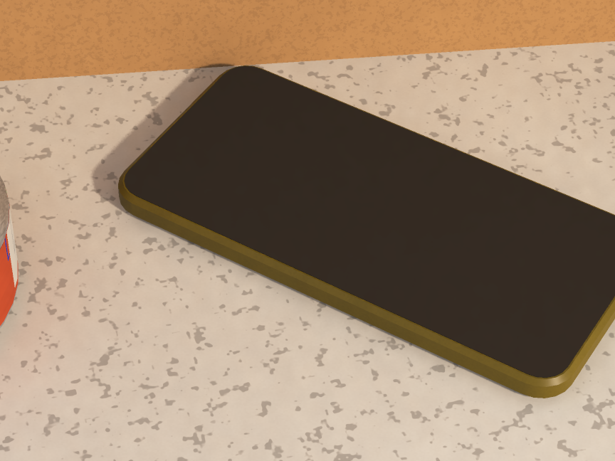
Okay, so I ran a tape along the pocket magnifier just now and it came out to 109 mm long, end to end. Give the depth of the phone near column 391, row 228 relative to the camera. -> Approx. 540 mm
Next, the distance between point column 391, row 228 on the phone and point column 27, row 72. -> Approx. 139 mm
